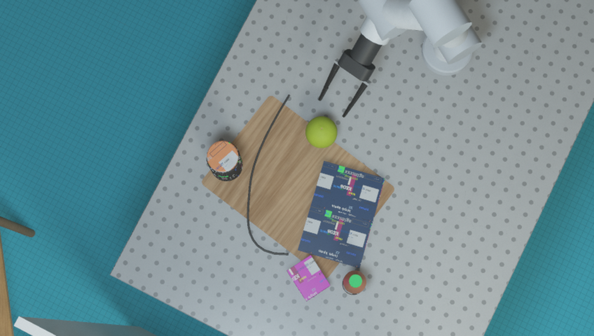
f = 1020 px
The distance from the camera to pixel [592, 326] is 336 cm.
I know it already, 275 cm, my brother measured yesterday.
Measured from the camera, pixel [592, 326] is 275 cm away.
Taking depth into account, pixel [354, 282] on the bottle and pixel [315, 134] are 31 cm apart.
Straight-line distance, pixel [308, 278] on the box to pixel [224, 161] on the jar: 29 cm.
